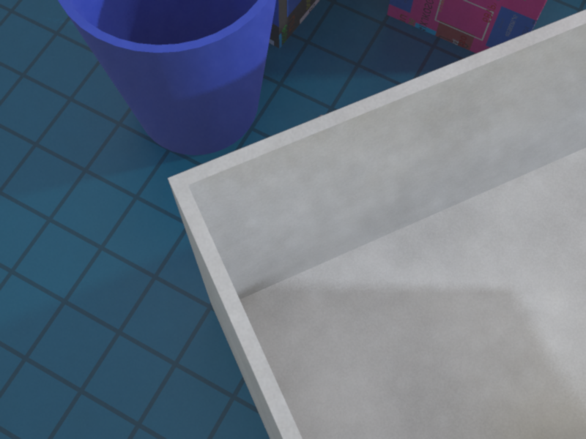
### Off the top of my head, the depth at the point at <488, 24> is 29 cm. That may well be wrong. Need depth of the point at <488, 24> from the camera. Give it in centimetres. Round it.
The z-distance from the camera to the point at <488, 24> is 34 cm.

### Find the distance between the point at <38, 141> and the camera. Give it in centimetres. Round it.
The distance from the camera to the point at <38, 141> is 34 cm.

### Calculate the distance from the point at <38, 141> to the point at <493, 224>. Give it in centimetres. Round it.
Measured in 3D, the distance from the point at <38, 141> to the point at <493, 224> is 20 cm.

